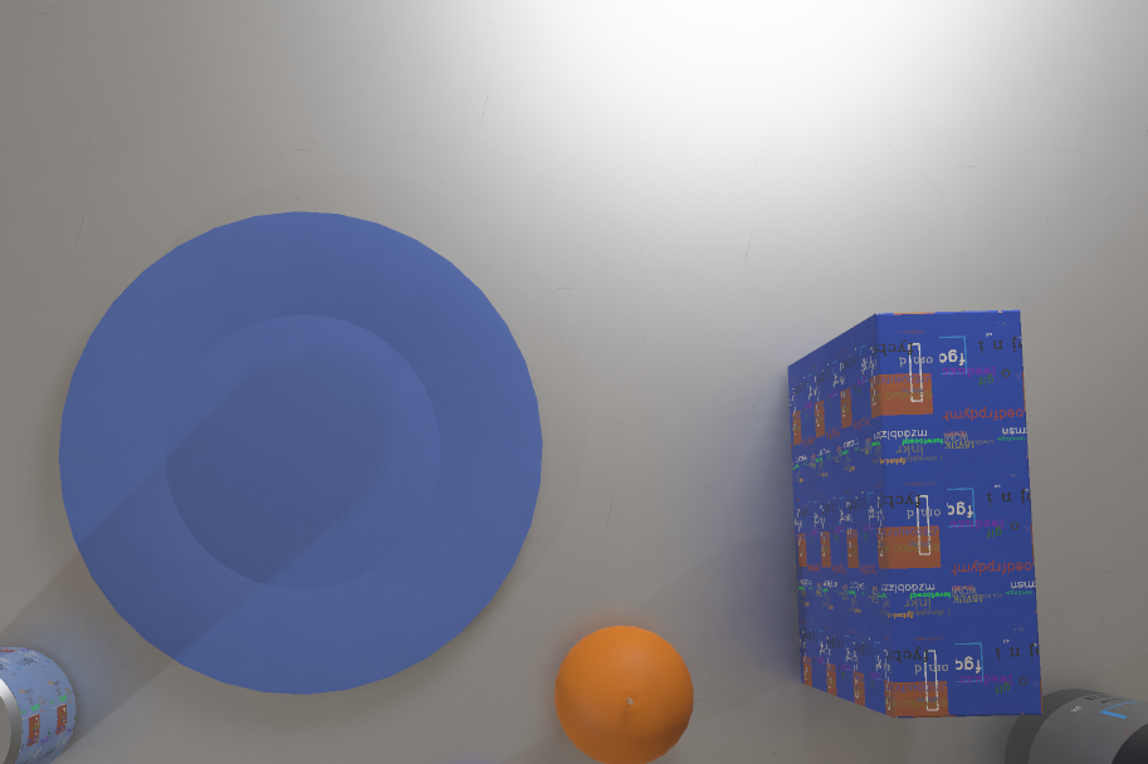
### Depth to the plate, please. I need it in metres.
The distance between the lens and the plate is 0.96 meters.

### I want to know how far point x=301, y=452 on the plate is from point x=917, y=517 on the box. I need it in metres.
The distance from point x=301, y=452 on the plate to point x=917, y=517 on the box is 0.344 meters.

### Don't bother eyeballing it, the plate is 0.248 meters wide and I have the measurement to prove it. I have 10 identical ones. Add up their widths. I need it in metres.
Going by the figure you gave, it's 2.48 meters.

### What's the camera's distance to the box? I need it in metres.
The depth of the box is 0.747 meters.

